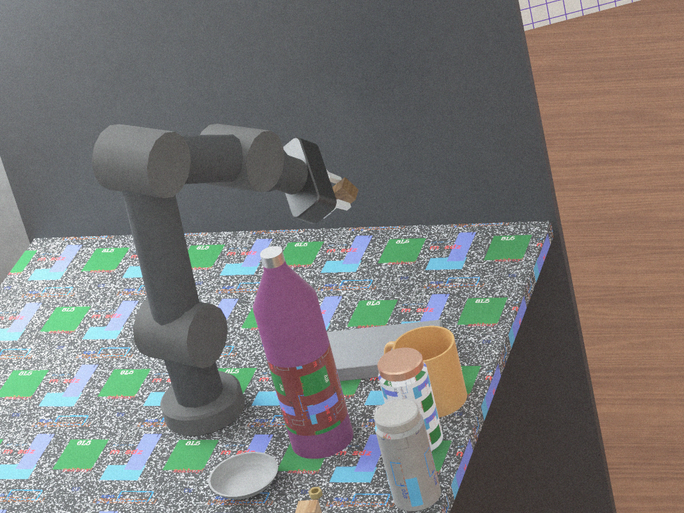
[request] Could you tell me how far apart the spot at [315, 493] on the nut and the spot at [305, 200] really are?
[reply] about 53 cm
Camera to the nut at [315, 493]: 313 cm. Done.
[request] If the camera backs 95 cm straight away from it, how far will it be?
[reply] 408 cm
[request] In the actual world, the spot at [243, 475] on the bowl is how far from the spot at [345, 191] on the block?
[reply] about 60 cm
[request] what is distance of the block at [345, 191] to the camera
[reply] about 359 cm
